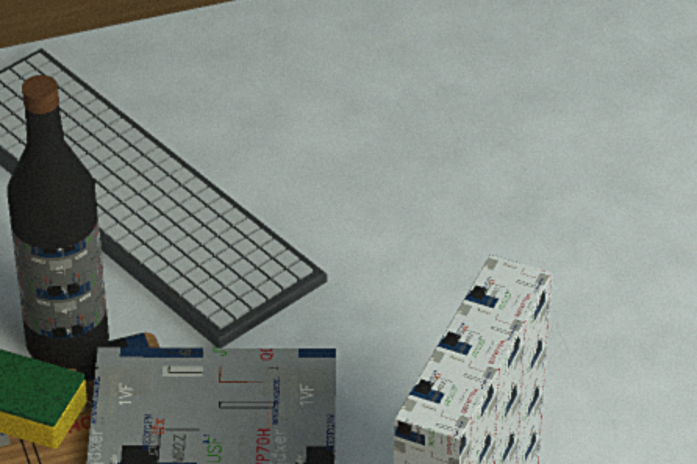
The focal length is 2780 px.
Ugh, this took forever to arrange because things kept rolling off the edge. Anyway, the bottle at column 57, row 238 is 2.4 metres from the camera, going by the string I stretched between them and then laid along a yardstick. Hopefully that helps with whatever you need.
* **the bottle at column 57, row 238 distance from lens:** 2.4 metres
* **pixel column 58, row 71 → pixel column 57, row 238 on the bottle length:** 0.43 metres
